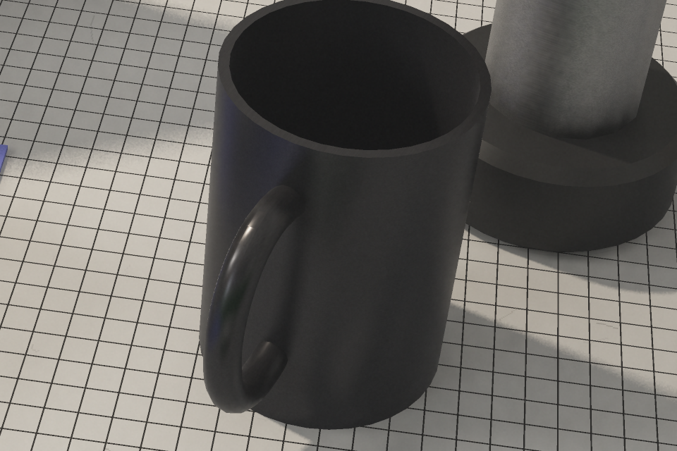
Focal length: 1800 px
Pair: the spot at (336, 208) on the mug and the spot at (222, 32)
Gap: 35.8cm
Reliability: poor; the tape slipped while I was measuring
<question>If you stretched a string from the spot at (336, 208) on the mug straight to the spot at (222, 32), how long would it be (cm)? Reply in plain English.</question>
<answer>It comes to 21.1cm.</answer>
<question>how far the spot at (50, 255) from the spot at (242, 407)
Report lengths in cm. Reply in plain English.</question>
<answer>11.1cm or so.</answer>
